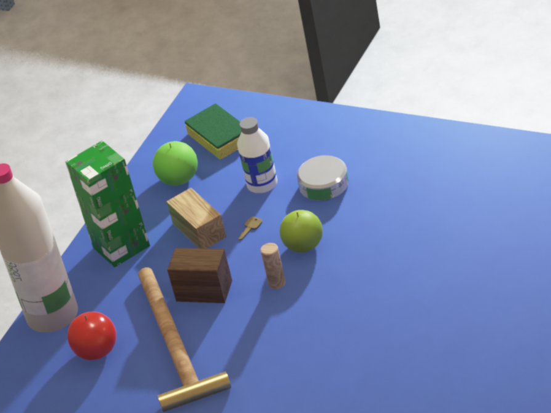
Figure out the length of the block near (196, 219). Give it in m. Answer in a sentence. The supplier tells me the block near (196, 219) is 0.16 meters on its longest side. Along its longest axis, the block near (196, 219) measures 0.16 meters.
